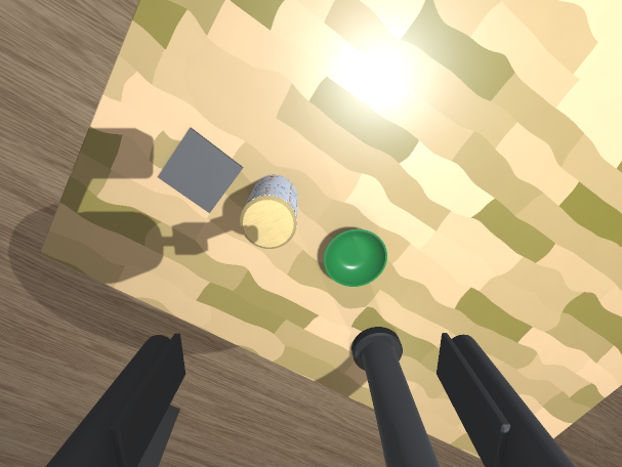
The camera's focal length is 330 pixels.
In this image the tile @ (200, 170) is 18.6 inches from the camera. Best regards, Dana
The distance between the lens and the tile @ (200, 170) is 18.6 inches.
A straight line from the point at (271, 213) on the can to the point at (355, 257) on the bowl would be 8 inches long.
